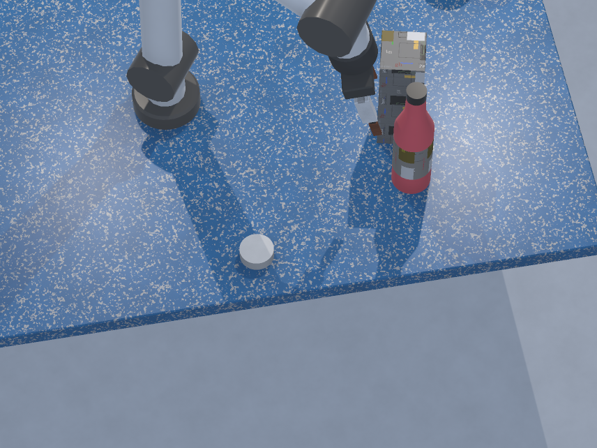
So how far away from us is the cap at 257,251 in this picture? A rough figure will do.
3.2 m.
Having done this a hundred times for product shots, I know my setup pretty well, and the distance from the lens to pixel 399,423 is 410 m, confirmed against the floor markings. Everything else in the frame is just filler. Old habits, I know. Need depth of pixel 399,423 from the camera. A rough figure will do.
It looks closer to 3.9 m, so I'd double-check that 410 m.
